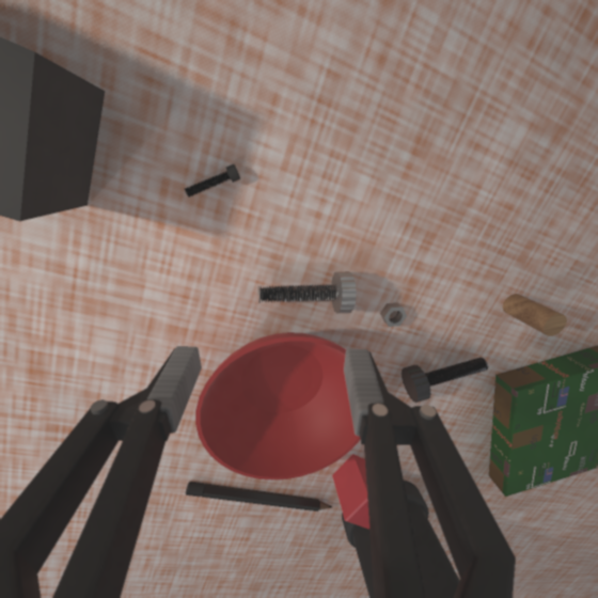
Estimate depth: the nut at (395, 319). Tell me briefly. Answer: The camera is 24 centimeters from the nut at (395, 319).
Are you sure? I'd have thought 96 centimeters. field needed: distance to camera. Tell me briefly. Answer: 24 centimeters from the camera.
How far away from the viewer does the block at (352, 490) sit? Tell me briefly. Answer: Roughly 27 centimeters.
